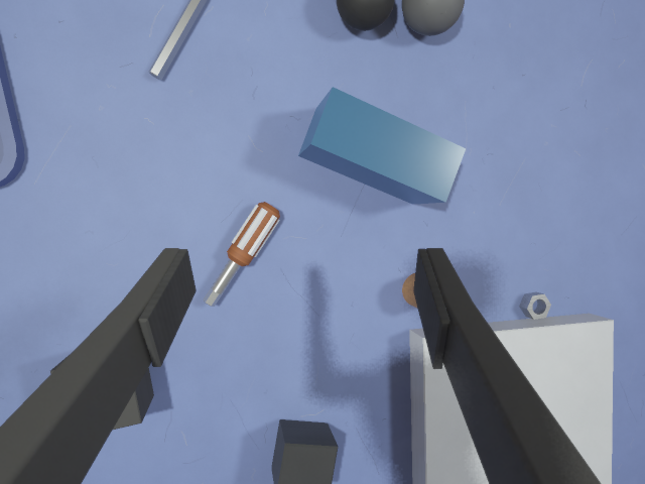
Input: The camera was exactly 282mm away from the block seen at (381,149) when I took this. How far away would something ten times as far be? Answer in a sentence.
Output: Going by the figure you gave, it's 2820mm.
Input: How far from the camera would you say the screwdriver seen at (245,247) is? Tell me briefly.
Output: 304mm.
